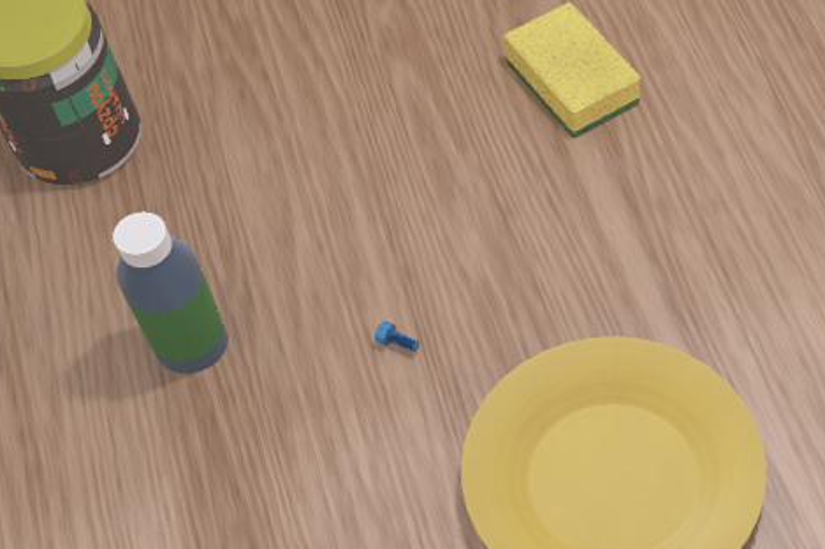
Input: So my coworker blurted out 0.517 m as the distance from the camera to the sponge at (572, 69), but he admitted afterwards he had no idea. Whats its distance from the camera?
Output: 0.971 m
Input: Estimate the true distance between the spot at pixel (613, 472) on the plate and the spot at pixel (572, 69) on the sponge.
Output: 0.308 m
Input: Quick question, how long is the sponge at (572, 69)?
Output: 0.095 m
